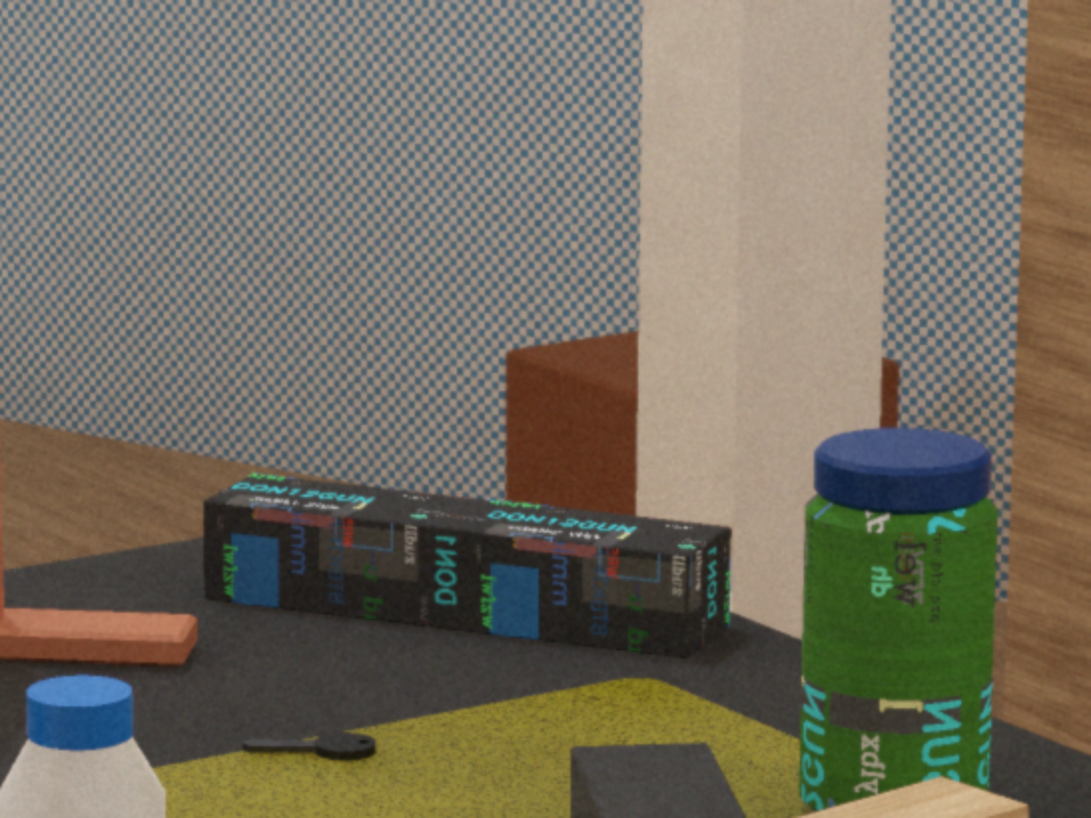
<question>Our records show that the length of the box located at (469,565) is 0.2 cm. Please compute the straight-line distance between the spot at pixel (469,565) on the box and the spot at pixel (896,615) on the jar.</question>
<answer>Around 0.28 m, point to point.</answer>
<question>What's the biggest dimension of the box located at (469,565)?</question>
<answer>I think there's been a mix-up: it looks like 0.2 m, not 0.2 cm.</answer>
